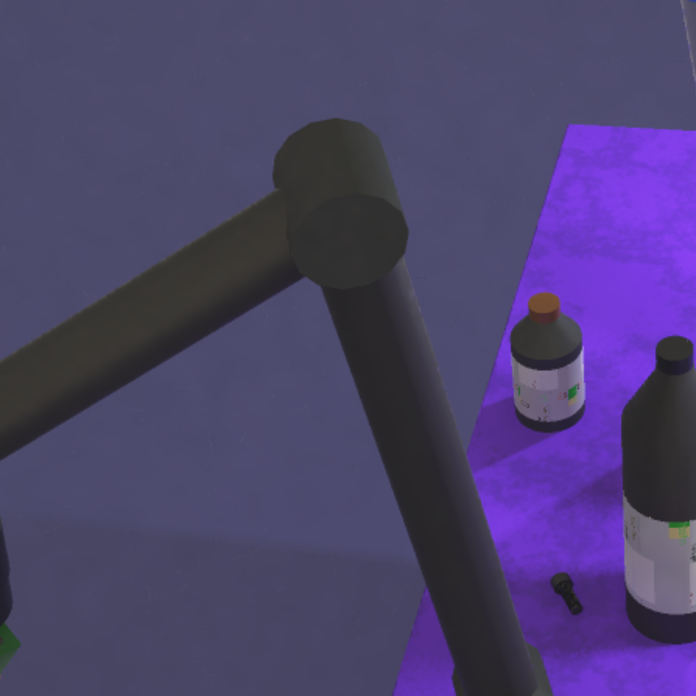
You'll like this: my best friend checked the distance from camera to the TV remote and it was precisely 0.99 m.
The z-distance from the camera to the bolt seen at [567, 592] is 2.1 m.
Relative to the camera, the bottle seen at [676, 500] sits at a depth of 1.94 m.
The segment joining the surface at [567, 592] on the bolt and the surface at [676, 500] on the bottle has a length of 0.2 m.
